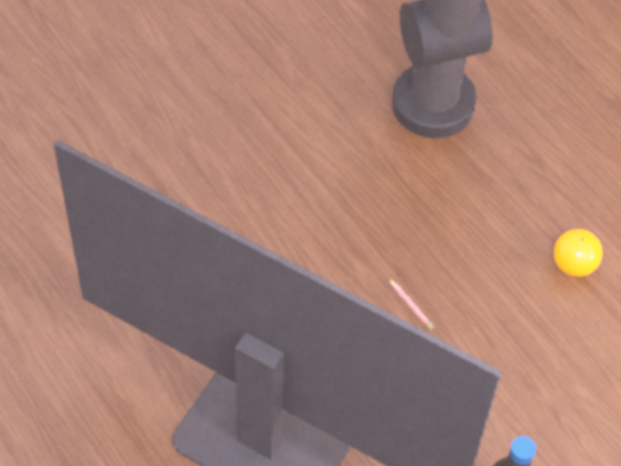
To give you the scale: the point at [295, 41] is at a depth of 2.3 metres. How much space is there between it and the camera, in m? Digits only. 2.3
